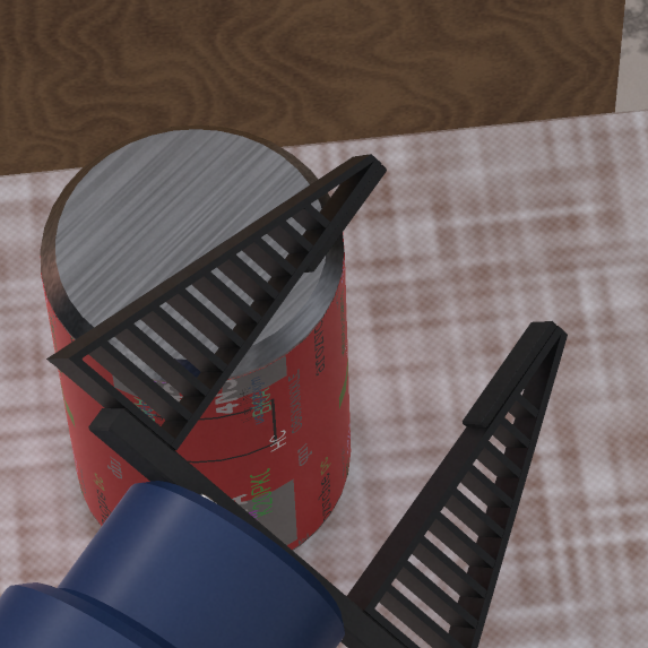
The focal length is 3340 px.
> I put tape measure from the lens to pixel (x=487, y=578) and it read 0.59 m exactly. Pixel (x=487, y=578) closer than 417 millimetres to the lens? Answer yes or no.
no
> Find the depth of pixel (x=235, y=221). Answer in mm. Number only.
650
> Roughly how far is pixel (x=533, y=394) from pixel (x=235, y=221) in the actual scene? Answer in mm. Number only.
82
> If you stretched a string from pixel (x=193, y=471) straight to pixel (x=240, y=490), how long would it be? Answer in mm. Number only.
111
